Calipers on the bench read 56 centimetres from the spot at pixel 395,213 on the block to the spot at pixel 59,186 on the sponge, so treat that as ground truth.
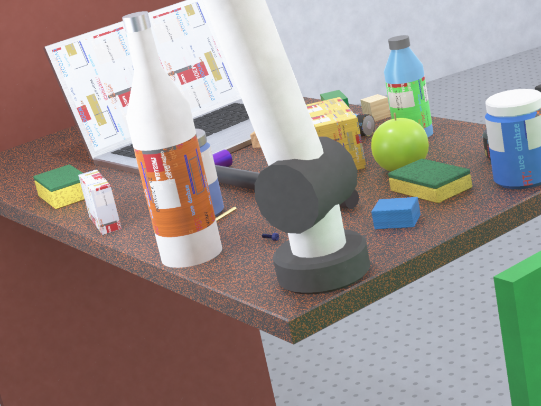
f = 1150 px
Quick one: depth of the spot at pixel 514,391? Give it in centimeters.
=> The depth is 91 centimetres.
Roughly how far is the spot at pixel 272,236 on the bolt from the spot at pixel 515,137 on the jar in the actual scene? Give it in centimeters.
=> Straight line: 31 centimetres.
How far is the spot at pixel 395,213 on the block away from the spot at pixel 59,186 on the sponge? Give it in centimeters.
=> It comes to 56 centimetres.
